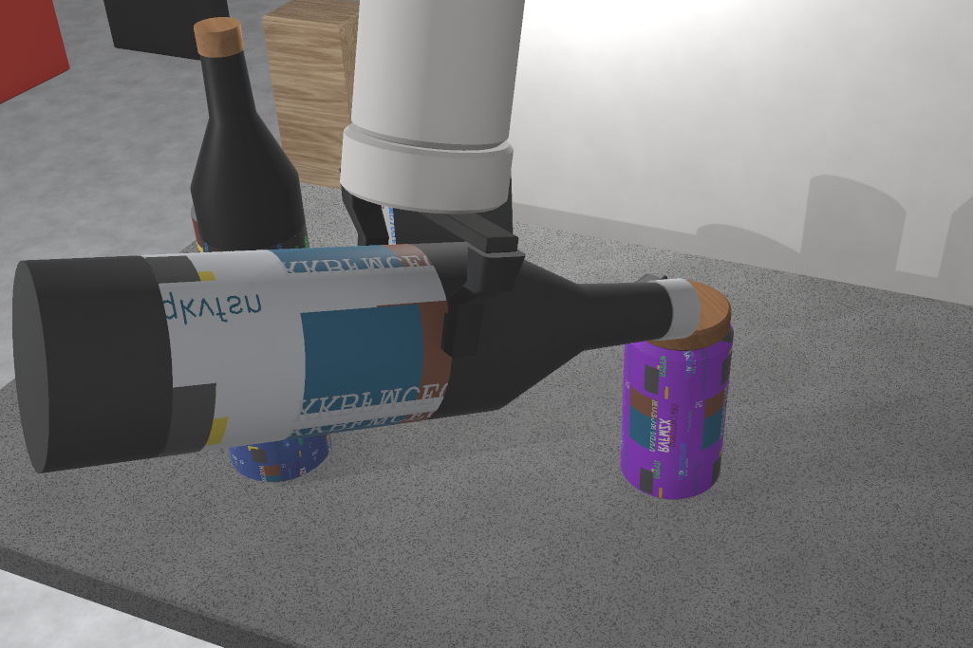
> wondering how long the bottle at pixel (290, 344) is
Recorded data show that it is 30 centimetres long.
30 centimetres
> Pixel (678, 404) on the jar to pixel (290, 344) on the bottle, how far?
36.9 centimetres
